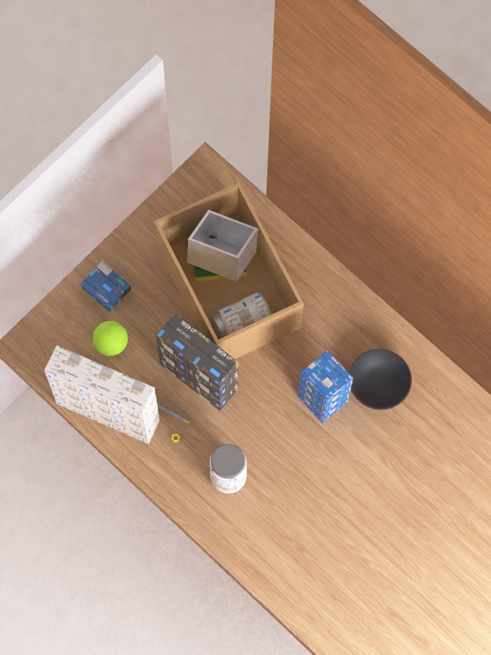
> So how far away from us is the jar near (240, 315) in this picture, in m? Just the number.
3.79
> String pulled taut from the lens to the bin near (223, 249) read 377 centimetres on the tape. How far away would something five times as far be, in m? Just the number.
18.85
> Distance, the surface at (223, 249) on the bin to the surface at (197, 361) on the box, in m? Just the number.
0.29
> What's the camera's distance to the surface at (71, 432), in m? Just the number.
4.7
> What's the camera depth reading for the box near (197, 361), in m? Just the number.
3.6
